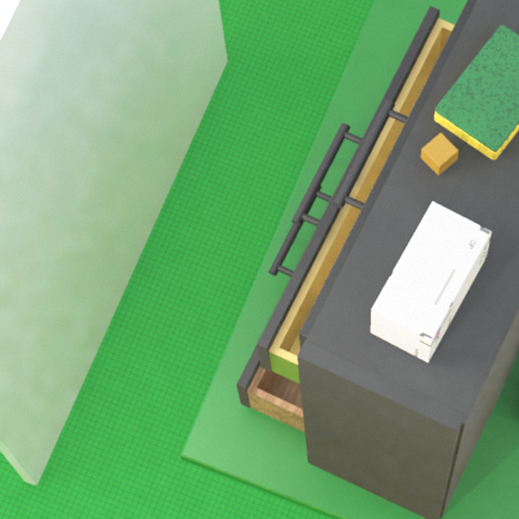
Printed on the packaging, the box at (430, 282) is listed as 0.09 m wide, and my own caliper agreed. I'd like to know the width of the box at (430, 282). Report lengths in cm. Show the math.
Actual size = 9.0 cm (as stated)
Answer: 9.0 cm
